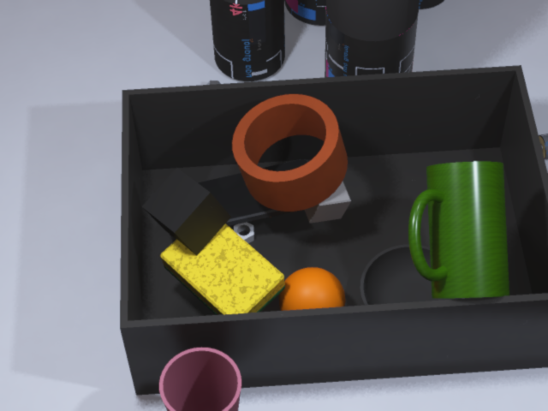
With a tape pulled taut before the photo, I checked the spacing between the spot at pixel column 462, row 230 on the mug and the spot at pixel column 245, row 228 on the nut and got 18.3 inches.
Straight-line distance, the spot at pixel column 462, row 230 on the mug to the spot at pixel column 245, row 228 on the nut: 18.3 inches.
